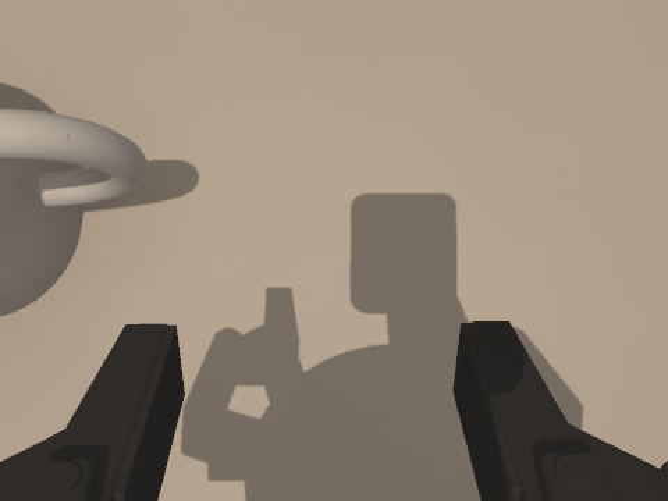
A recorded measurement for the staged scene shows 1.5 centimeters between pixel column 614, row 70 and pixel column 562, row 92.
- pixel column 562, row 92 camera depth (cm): 18.3
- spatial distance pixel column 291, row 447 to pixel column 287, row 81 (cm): 9.6
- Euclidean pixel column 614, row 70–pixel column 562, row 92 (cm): 1.5
